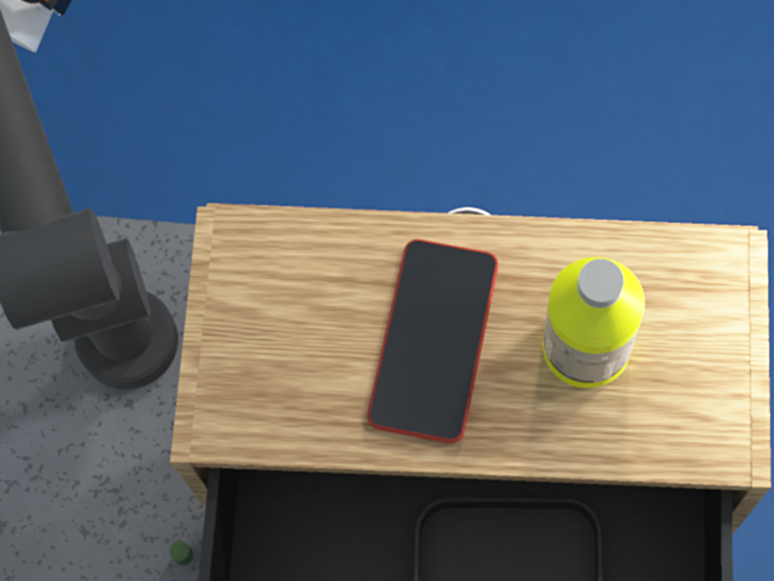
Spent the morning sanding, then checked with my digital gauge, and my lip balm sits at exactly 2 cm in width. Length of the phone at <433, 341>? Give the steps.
Depth ~ 124.2 cm
Endpoints: (413, 436), (452, 245)
Size in pixels = sqrt((452 - 413)**2 + (436 - 245)**2) = 195 px
Focal length ~ 1690 px
Real size = depth * size in pixels / focal length = 124.2 * 195 / 1690 = 14.3 cm
